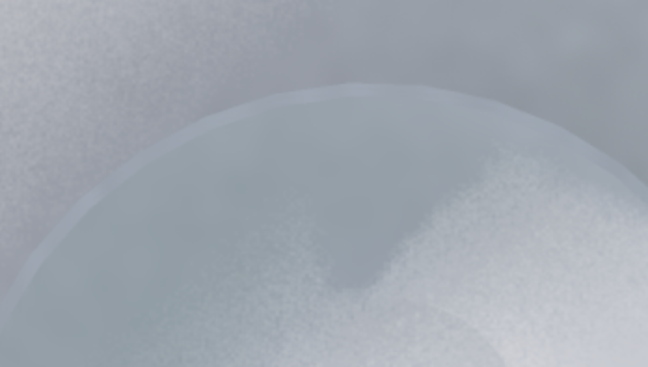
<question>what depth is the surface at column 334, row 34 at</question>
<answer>24.7 cm</answer>
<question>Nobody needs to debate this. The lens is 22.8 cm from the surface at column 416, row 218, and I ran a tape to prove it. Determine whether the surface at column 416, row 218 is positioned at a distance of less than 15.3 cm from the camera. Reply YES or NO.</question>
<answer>NO</answer>
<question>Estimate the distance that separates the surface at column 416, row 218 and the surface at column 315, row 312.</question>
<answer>4 cm</answer>
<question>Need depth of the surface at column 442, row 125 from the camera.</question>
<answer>19.6 cm</answer>
